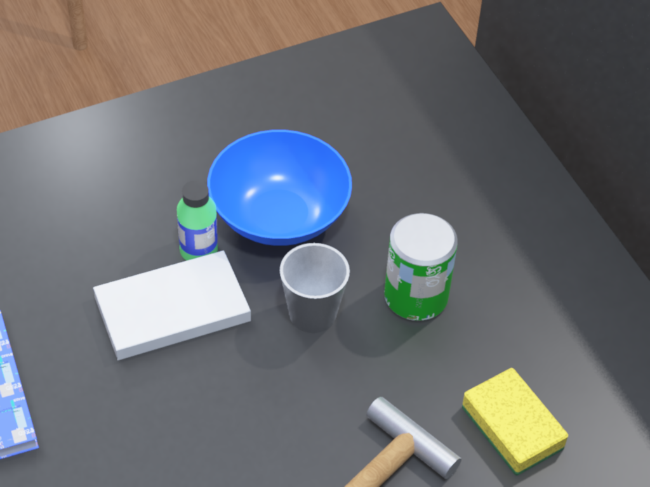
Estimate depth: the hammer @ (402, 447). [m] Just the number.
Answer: 1.52
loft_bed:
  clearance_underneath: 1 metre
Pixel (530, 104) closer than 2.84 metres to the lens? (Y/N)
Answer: Y.
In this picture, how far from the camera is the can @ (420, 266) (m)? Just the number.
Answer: 1.57
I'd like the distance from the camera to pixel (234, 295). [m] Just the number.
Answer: 1.65
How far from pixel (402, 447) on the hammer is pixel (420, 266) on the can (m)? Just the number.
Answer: 0.2
